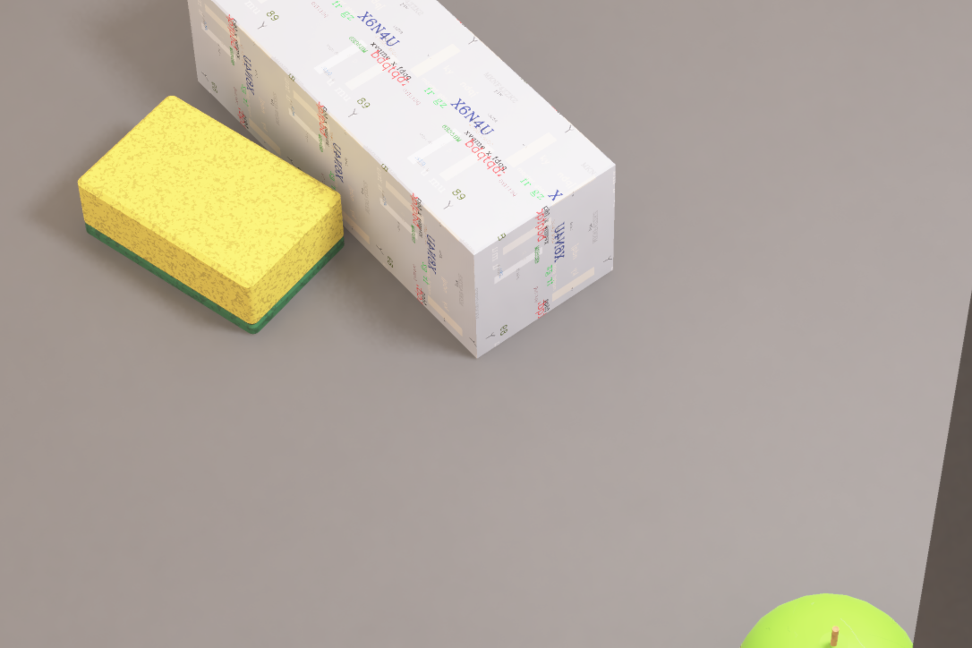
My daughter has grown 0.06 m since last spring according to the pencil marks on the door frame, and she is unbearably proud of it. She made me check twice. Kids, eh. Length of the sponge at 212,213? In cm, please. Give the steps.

Depth: about 136.8 cm
Endpoints: (110, 149), (314, 275)
Size in the image = sqrt((314 - 110)^2 + (275 - 149)^2) = 240 px
Focal length: about 3270 px
Actual size = depth * size in the image / focal length = 136.8 * 240 / 3270 = 10.0 cm
